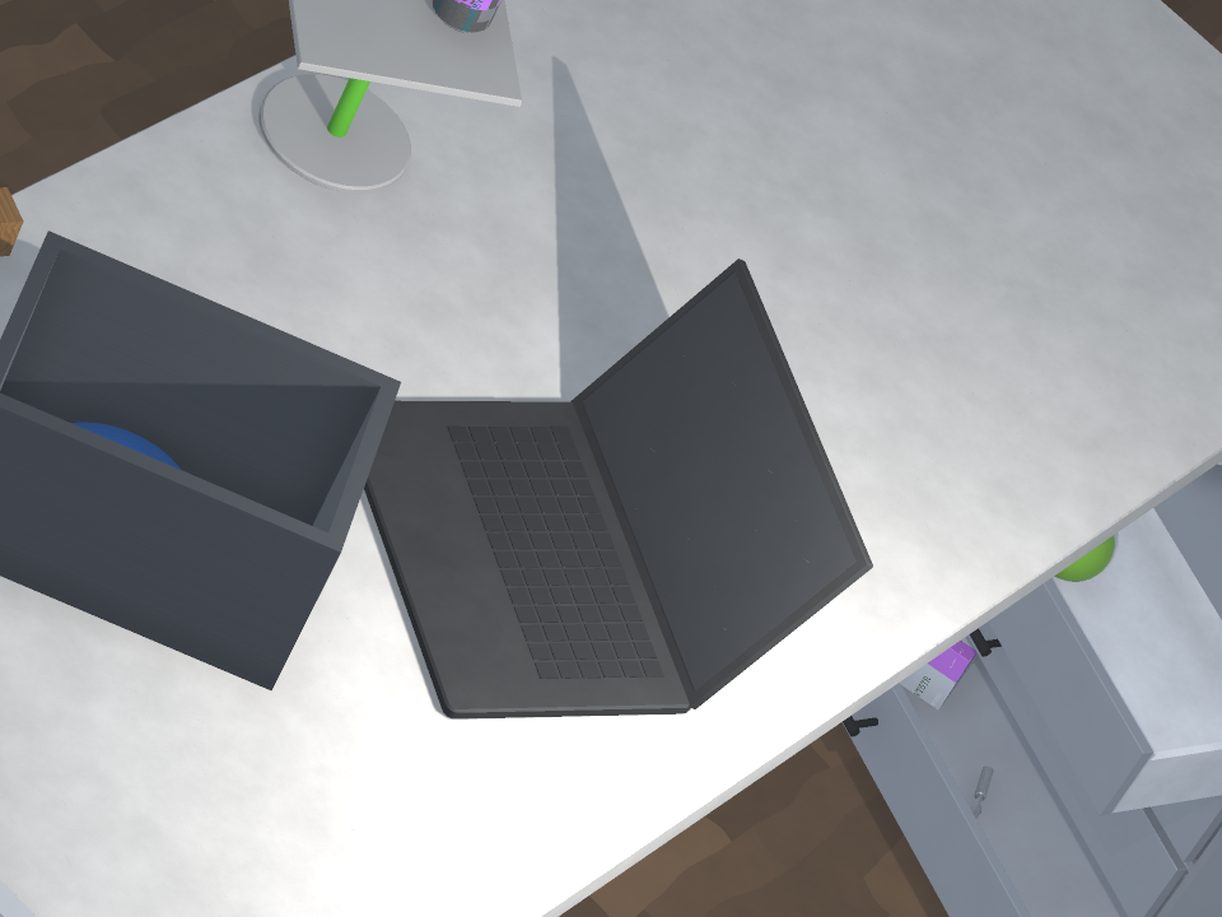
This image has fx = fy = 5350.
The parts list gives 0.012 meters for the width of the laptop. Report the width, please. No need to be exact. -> It looks closer to 0.4 meters, so I'd double-check that 0.012 meters.
